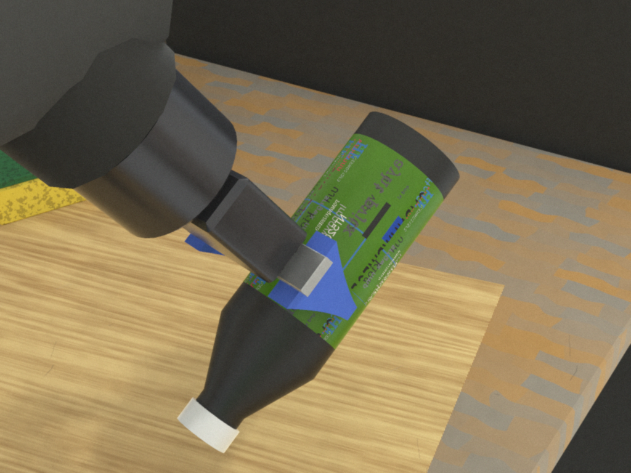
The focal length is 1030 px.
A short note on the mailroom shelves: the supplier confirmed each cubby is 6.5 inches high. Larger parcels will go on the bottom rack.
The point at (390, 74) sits 39 inches from the camera.
